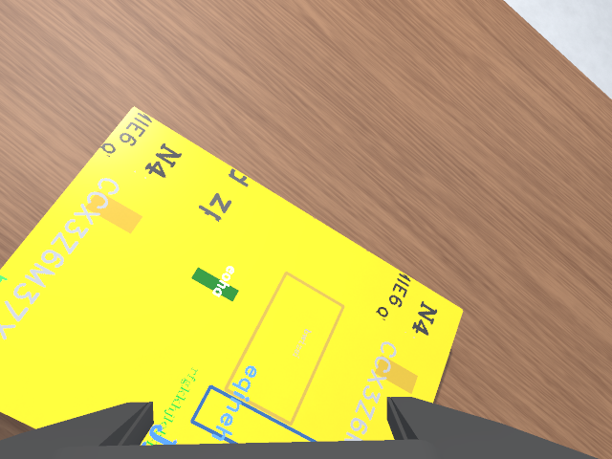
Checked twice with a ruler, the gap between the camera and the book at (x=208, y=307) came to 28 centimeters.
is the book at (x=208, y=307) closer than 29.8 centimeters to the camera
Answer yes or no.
yes
